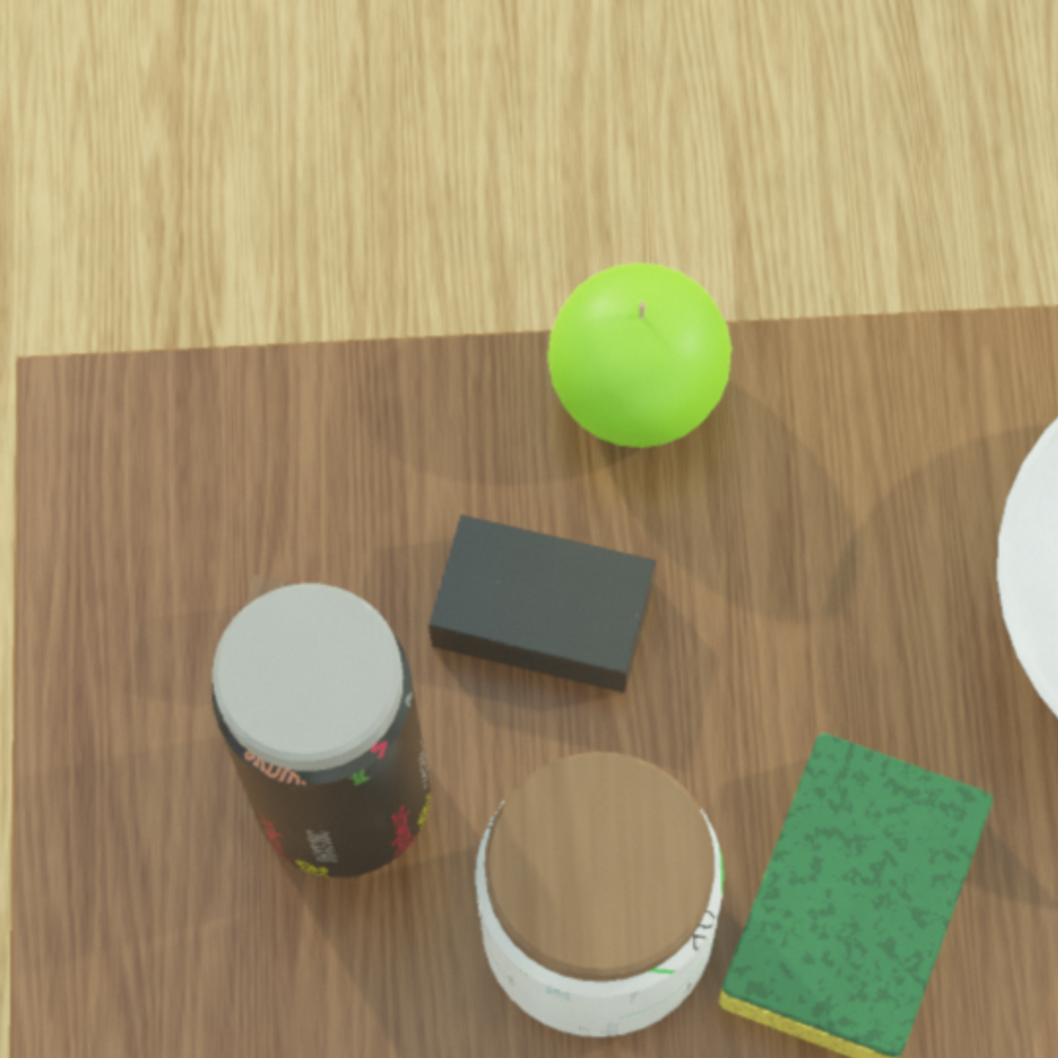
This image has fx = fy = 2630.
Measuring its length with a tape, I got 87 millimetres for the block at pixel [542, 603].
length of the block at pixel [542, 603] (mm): 87
